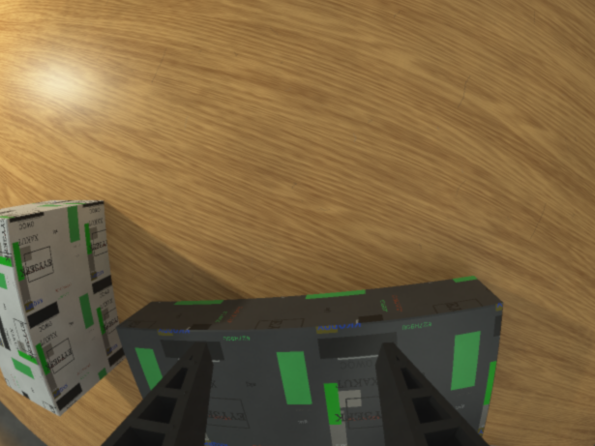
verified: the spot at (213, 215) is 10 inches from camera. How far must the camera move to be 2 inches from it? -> 8 inches
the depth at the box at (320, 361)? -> approx. 7.8 inches
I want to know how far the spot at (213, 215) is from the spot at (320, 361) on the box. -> approx. 5.4 inches
